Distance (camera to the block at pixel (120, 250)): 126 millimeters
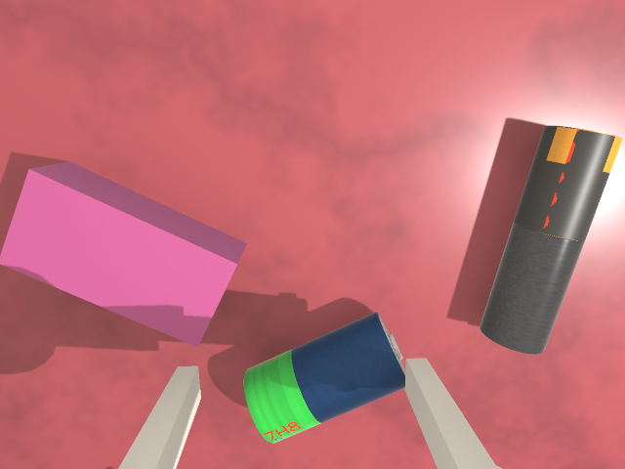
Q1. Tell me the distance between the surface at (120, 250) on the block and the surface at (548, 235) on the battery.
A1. 127 millimeters.

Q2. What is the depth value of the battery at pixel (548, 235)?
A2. 129 millimeters.

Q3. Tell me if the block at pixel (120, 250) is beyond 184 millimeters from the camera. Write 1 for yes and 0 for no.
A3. 0

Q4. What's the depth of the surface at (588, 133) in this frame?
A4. 121 millimeters.

